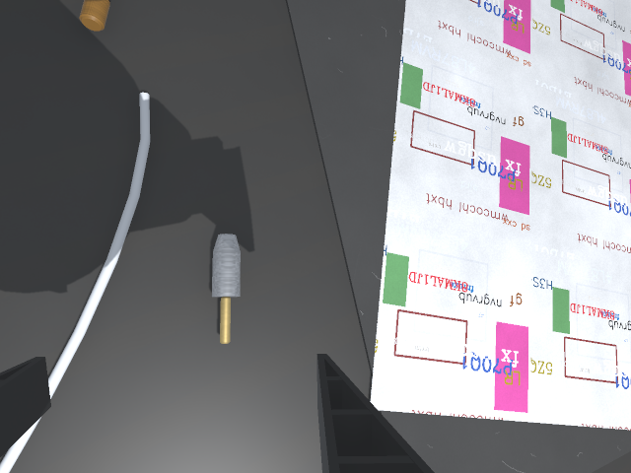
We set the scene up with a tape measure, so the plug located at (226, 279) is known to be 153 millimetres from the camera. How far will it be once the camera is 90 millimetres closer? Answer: 63 millimetres
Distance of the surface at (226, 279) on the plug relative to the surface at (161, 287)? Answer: Around 26 millimetres
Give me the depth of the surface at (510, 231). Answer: Around 220 millimetres
